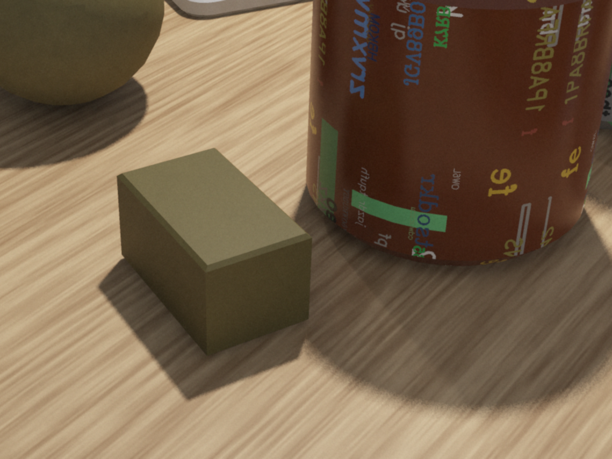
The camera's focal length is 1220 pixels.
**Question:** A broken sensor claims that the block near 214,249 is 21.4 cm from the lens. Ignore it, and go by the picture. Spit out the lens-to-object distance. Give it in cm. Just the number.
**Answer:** 28.5

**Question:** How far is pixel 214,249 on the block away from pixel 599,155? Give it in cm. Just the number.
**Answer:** 15.1

